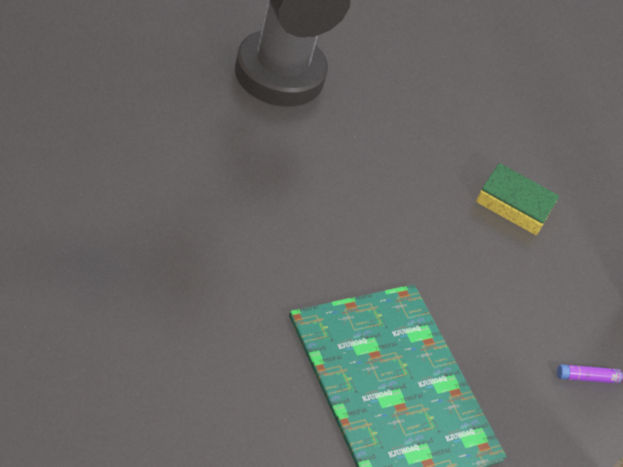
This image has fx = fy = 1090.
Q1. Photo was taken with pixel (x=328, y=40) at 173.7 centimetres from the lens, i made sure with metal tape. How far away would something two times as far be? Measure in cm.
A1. 347.4 centimetres.

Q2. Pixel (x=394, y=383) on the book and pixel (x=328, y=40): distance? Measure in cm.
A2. 64.1 centimetres.

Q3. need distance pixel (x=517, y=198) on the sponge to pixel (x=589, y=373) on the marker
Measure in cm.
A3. 28.3 centimetres.

